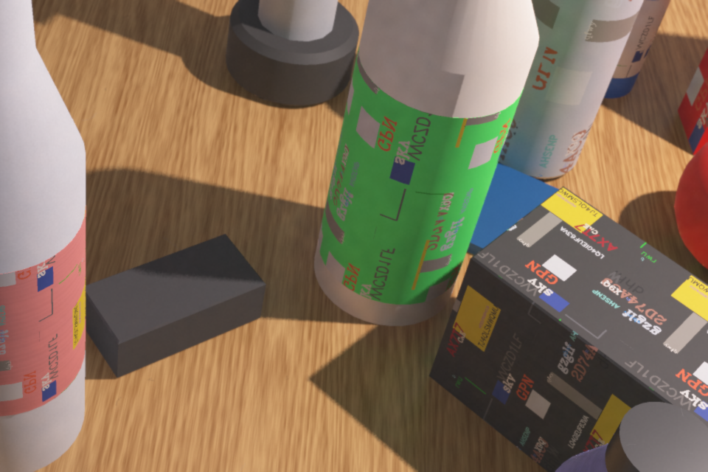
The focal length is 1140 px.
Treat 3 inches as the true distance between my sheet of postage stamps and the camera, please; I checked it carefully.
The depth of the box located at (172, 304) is 19 inches.
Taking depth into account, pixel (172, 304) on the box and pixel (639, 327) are 7 inches apart.
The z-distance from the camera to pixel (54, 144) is 13 inches.
